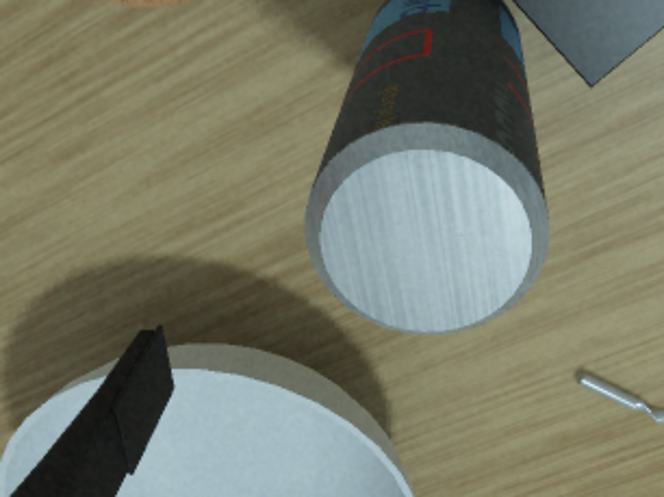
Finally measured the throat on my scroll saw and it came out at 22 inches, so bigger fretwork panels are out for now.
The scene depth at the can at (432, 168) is 7 inches.
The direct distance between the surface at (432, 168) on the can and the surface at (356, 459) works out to 10 inches.
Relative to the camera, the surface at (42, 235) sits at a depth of 14 inches.
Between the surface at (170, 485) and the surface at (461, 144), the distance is 12 inches.
